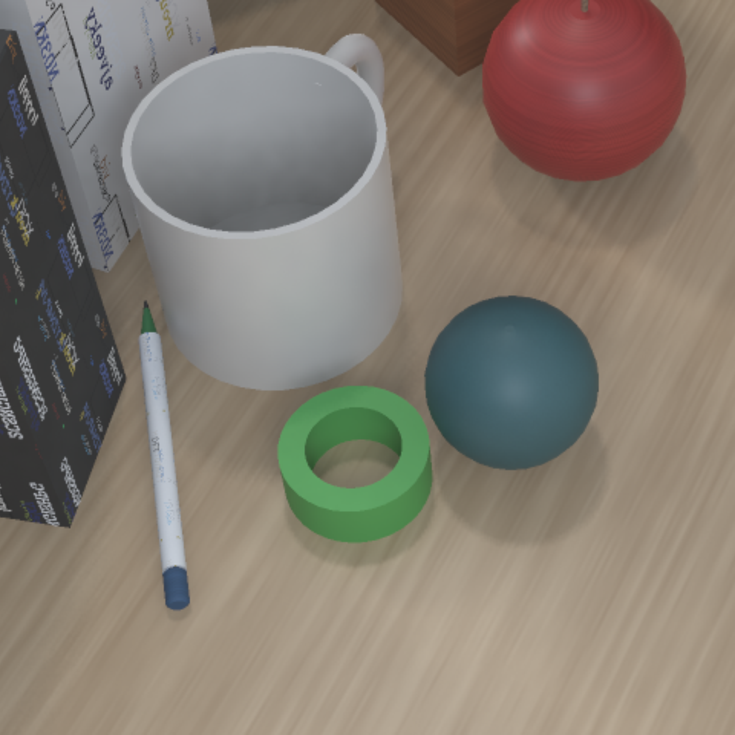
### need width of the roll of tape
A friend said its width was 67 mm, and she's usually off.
Approx. 48 mm

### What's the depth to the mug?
Approx. 662 mm

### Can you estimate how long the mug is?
Approx. 117 mm

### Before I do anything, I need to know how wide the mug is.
Approx. 83 mm

